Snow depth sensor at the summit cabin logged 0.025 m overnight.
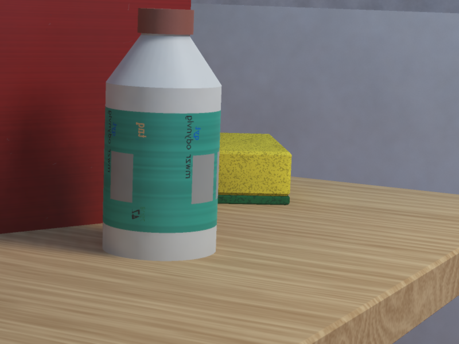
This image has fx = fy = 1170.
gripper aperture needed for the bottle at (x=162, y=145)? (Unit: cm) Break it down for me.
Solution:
Depth ~ 62.2 cm
Opposite edges: (104, 133), (219, 136)
Apparent span = sqrt((219 - 104)**2 + (136 - 133)**2) = 115 px
Actual span = depth * apparent span / focal length = 62.2 * 115 / 1170 = 6.1 cm
